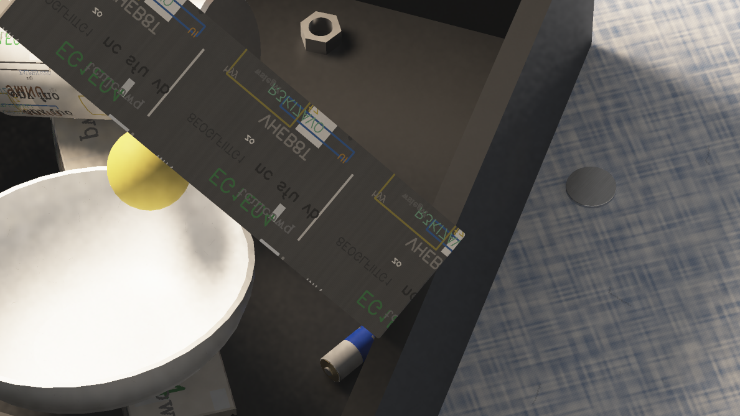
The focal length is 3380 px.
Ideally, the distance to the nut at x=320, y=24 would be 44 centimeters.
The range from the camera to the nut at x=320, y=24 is 176 centimeters.
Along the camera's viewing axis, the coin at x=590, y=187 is 170 centimeters out.
